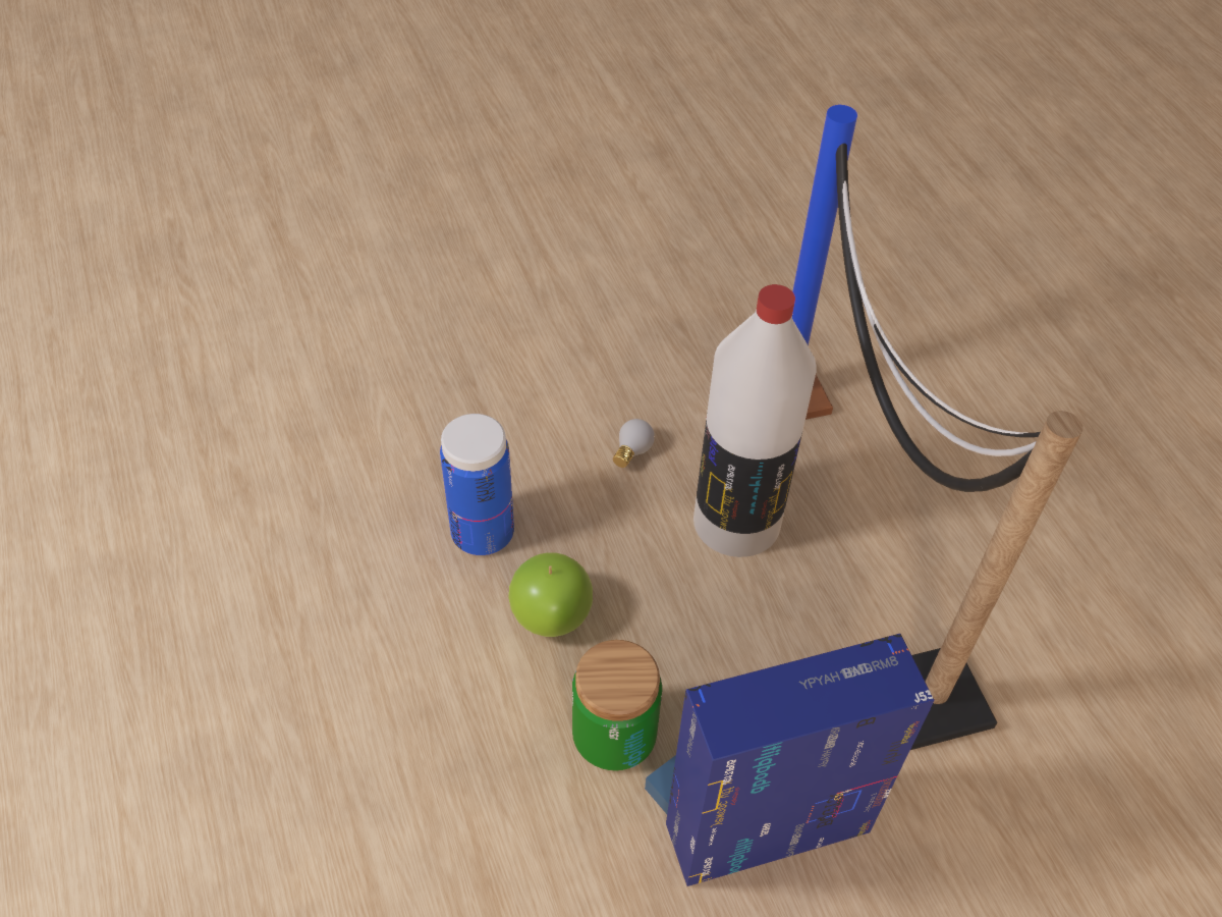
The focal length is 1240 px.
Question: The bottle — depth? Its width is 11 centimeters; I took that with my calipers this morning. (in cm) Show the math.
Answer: True span: about 11.0 cm (your figure)
Edges: (707, 413), (803, 427)
Apparent span = sqrt((803 - 707)^2 + (427 - 413)^2) = 97 px
Depth = focal length * true span / apparent span = 1240 * 11.0 / 97 = 140.6 cm
